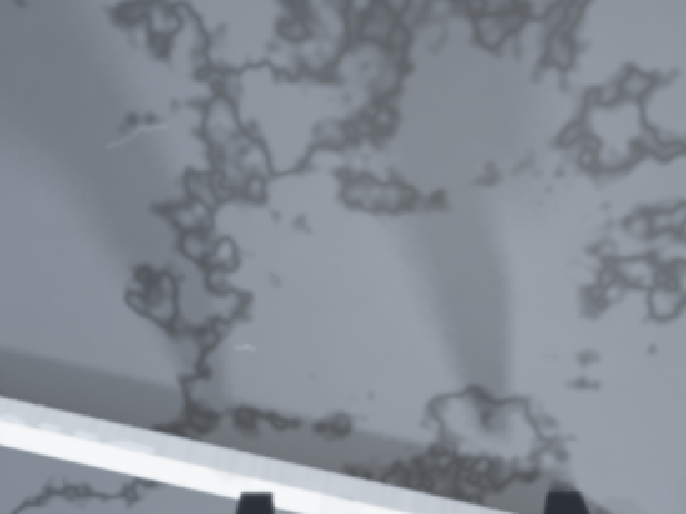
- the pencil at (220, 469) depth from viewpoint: 0.144 metres
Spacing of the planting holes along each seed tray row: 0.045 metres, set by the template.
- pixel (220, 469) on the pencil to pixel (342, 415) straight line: 0.024 metres
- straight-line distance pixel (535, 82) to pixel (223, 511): 0.098 metres
